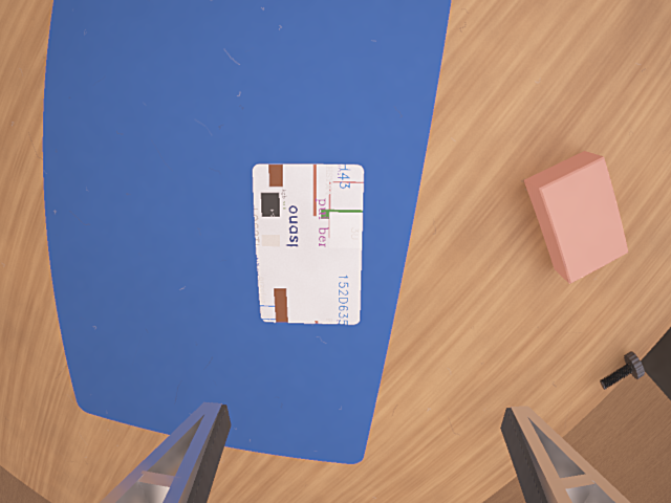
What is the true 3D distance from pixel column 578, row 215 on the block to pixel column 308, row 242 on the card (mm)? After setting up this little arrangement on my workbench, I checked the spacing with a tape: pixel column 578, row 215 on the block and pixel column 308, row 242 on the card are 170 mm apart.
170 mm

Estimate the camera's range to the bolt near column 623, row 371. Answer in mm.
288 mm

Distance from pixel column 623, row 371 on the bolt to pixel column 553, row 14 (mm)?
275 mm

